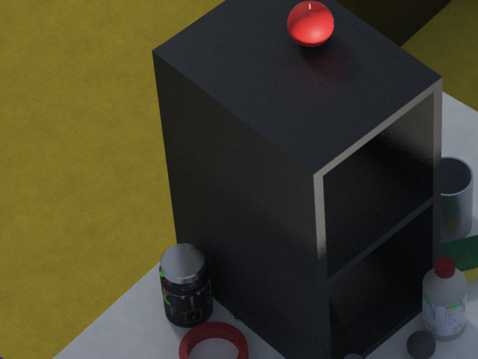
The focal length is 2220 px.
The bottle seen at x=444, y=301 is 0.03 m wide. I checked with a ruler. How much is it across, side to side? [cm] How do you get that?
Physical size ≈ 3.0 cm (your figure)
No estimate is needed, so the answer is 3.0 cm.
